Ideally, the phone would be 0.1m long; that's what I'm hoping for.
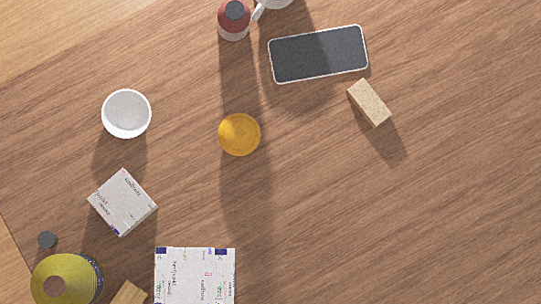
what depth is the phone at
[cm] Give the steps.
Real size: about 15.6 cm
Edges: (271, 62), (364, 45)
Size in the image = sqrt((364 - 271)^2 + (62 - 45)^2) = 95 px
Focal length: about 1210 px
Depth = focal length * real size / size in the image = 1210 * 15.6 / 95 = 198.7 cm
